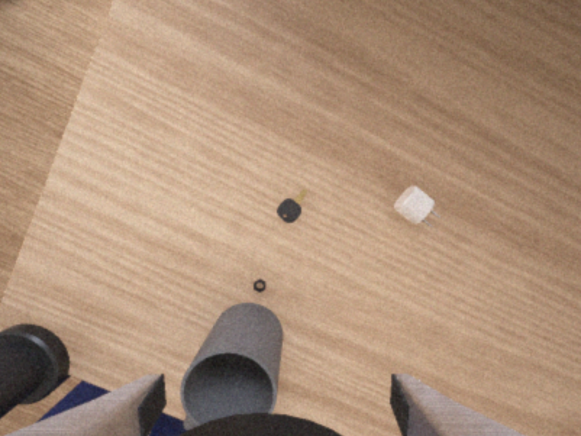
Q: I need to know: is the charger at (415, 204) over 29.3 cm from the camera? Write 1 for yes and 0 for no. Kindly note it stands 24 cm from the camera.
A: 0
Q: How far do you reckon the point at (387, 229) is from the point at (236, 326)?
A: Straight-line distance, the point at (387, 229) to the point at (236, 326): 14.8 cm.
